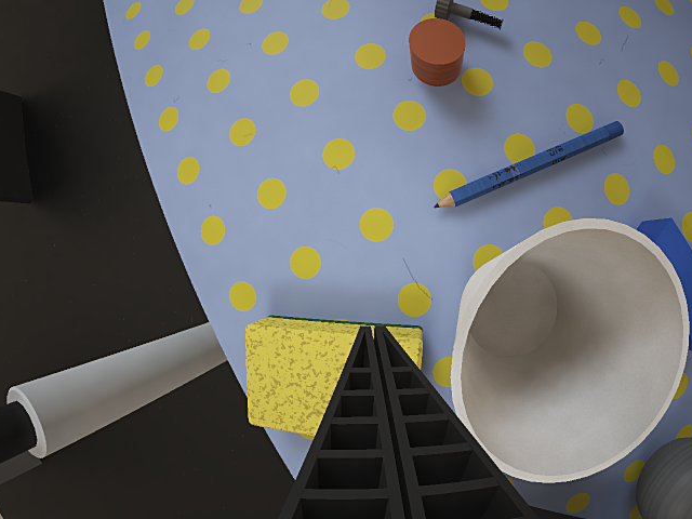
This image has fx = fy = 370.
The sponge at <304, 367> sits 18.5 cm from the camera.
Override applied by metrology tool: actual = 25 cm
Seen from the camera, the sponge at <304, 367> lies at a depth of 25 cm.
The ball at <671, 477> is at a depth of 17.5 cm.
